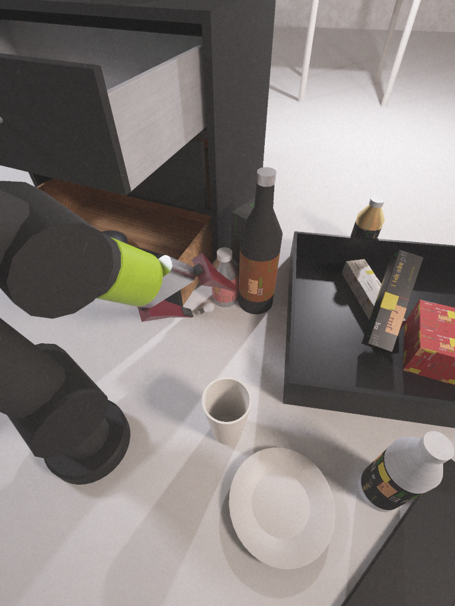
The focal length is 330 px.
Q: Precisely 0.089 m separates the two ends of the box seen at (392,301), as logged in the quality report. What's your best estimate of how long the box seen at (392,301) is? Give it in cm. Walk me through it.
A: Real span ≈ 8.9 cm (from the question)
Answer: 8.9 cm
